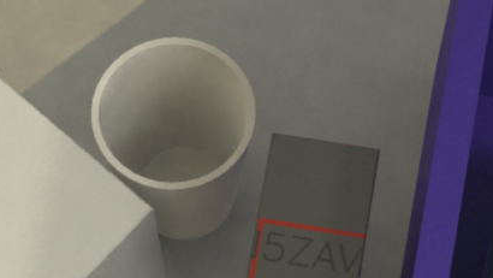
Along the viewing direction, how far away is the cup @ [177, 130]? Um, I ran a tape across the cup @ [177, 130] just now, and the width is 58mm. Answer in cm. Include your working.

Real size ~ 5.8 cm (from the question)
Edge pixels: (118, 179), (248, 83)
Apparent size = sqrt((248 - 118)**2 + (179 - 83)**2) = 162 px
Focal length ~ 1750 px
Depth = focal length * real size / apparent size = 1750 * 5.8 / 162 = 62.7 cm
